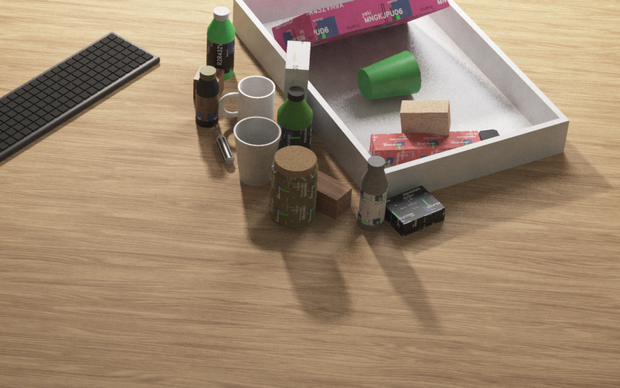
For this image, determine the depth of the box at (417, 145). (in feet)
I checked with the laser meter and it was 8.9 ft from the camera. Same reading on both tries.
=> 8.9 ft
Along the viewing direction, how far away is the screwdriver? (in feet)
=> 8.9 ft
